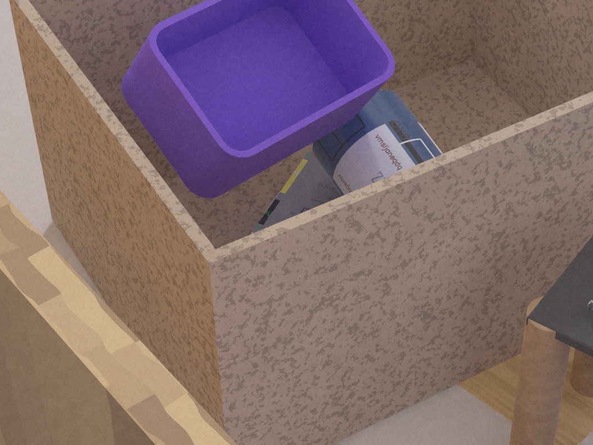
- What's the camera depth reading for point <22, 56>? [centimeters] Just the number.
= 103.4
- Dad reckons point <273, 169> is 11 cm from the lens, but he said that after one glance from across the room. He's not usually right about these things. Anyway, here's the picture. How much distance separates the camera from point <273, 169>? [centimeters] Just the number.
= 118.7
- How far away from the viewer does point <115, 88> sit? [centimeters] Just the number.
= 109.5
